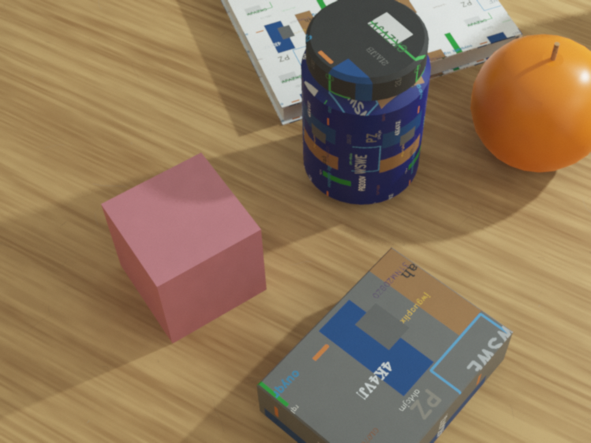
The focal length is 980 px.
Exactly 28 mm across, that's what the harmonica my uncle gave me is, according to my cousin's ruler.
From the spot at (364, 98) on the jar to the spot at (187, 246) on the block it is 101 mm.
